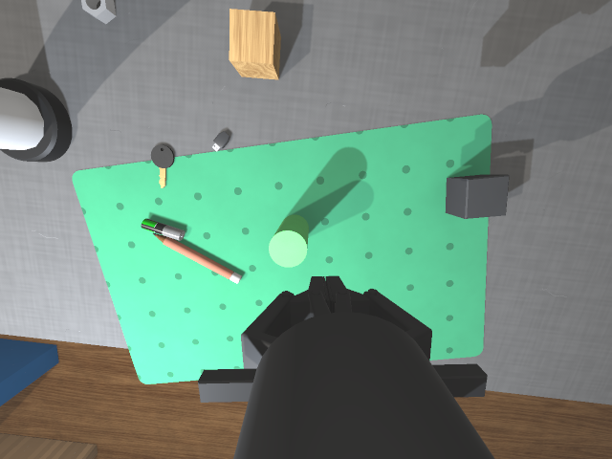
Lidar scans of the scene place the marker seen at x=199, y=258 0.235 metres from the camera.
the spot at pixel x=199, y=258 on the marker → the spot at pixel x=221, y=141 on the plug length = 0.111 metres
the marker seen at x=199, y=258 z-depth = 0.235 metres
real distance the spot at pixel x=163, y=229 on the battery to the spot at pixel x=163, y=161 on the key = 0.062 metres
